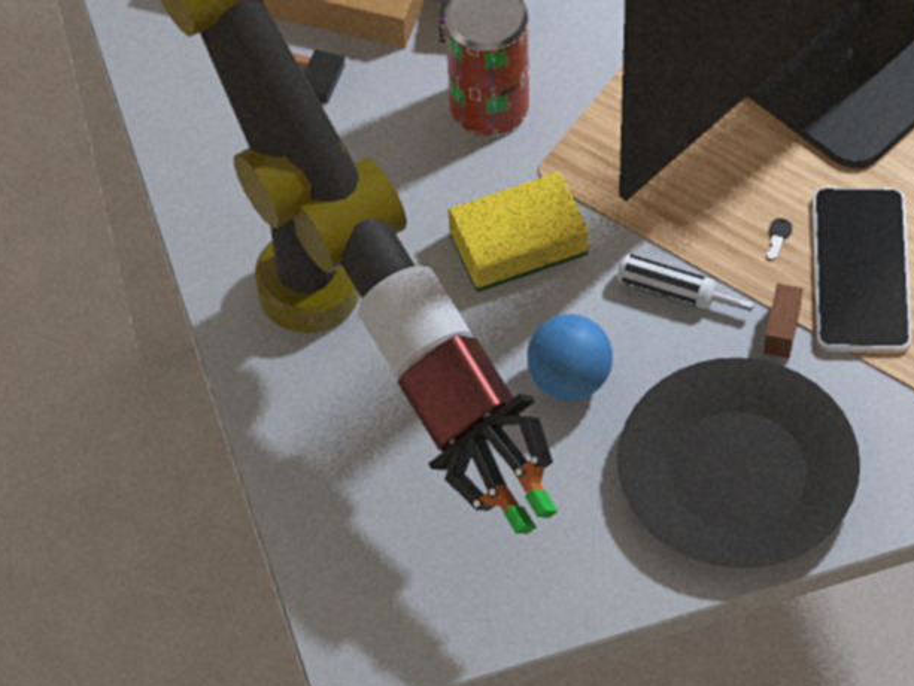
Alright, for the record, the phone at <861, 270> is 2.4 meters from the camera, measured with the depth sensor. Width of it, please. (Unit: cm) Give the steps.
Distance ≈ 240.0 cm (from the question)
Edge pixels: (814, 271), (906, 269)
Span in pixels = sqrt((906 - 814)^2 + (271 - 269)^2) = 92 px
Focal length ≈ 3000 px
Real span = distance * span in pixels / focal length = 240.0 * 92 / 3000 = 7.4 cm
